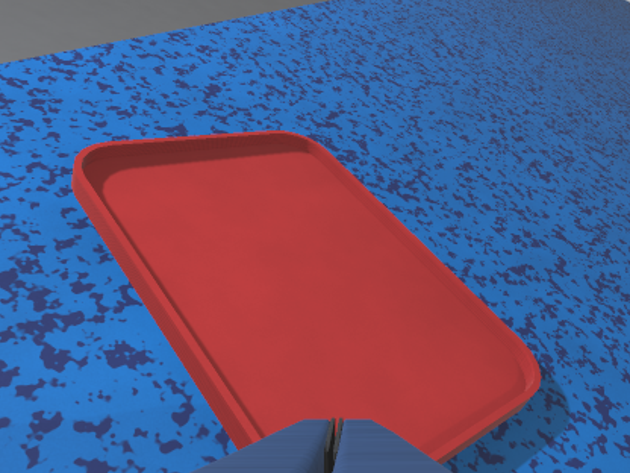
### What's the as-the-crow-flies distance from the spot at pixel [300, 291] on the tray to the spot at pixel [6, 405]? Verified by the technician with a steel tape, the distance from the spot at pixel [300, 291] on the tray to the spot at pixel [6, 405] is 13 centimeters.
13 centimeters

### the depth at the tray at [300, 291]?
29.5 centimeters

